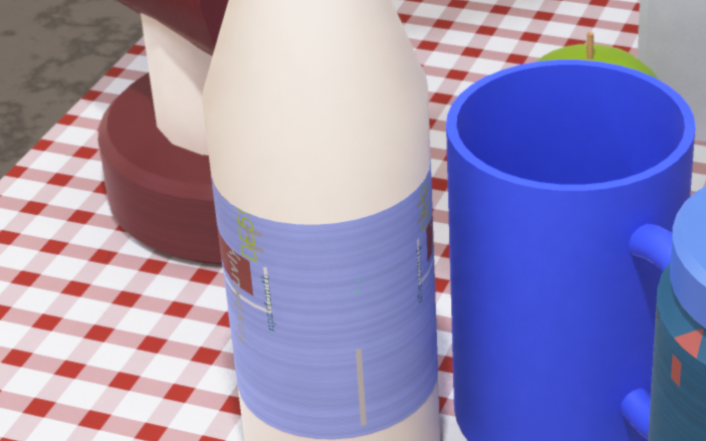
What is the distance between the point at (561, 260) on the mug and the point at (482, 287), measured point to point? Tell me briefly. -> My estimate is 3 cm.
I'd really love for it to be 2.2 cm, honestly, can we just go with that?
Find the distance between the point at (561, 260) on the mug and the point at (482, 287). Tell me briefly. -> That's roughly 3 cm.
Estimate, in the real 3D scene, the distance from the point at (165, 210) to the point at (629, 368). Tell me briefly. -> Around 19.3 cm, point to point.
